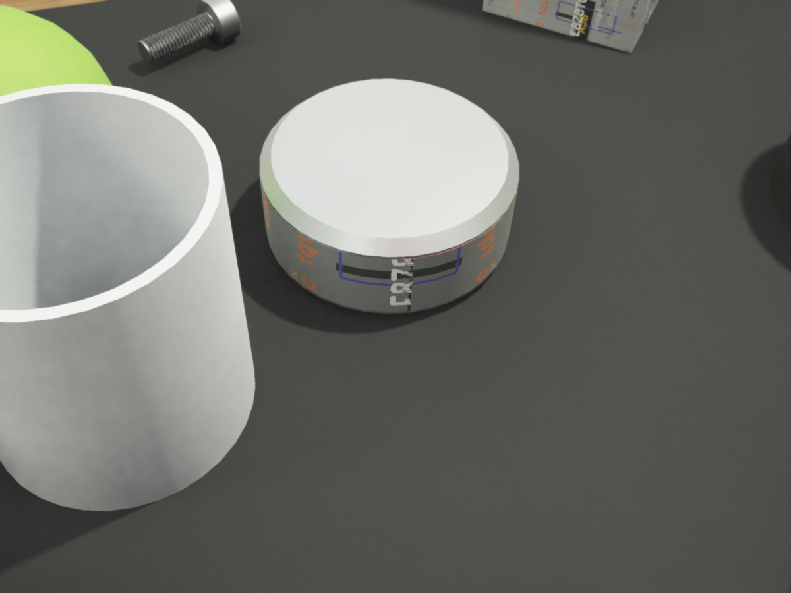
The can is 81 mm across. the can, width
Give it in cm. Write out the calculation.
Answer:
Actual span = 8.1 cm (your figure)
There's nothing to calculate: the width is 8.1 cm.
